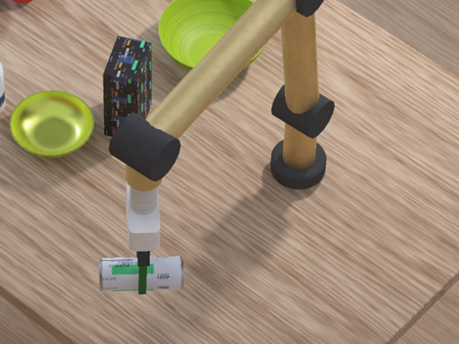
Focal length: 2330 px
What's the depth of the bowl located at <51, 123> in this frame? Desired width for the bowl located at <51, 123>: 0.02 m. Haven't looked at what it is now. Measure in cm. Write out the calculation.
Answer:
Actual size ≈ 14.6 cm
Endpoints: (9, 123), (93, 123)
Size in the image = 93 − 9 = 84 px
Distance from the camera = focal length × actual size / size in the image = 2330 × 14.6 / 84 = 405.0 cm
